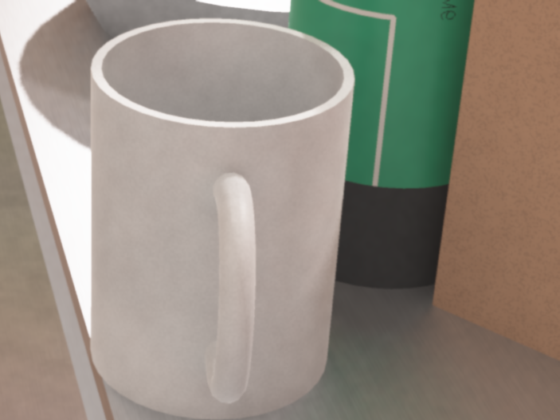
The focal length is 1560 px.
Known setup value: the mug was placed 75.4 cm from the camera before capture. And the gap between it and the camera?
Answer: 75.4 cm
